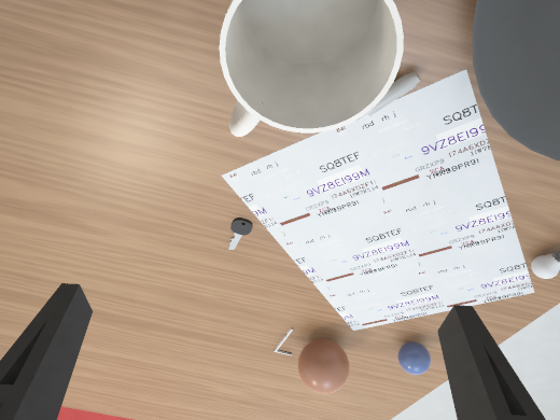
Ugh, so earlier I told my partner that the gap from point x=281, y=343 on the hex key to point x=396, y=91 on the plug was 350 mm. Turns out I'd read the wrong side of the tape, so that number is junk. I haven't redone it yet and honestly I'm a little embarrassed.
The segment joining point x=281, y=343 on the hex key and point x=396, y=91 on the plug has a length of 397 mm.
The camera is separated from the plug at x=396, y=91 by 297 mm.
